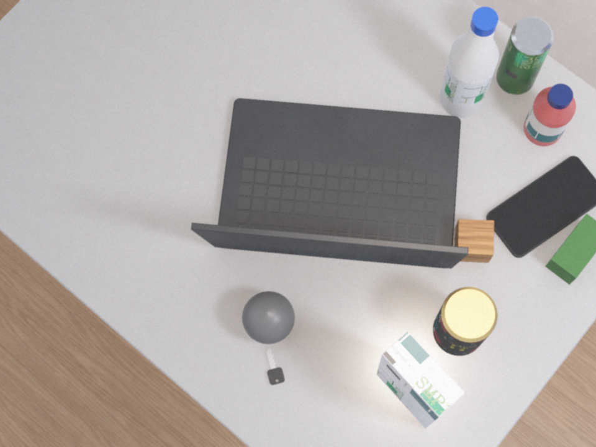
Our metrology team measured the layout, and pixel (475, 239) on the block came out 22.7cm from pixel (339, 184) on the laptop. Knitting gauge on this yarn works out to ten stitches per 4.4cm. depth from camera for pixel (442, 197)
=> approx. 150.5cm
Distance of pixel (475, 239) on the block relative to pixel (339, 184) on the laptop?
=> 22.7cm
